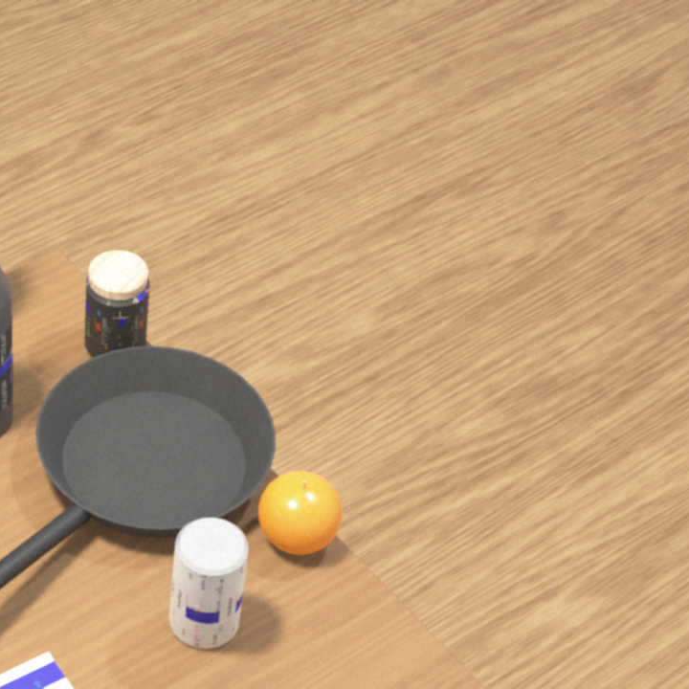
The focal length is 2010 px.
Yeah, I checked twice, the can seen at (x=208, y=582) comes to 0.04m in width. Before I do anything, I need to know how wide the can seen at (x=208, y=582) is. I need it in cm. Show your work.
Physical span = 4.0 cm (from the question)
Answer: 4.0 cm
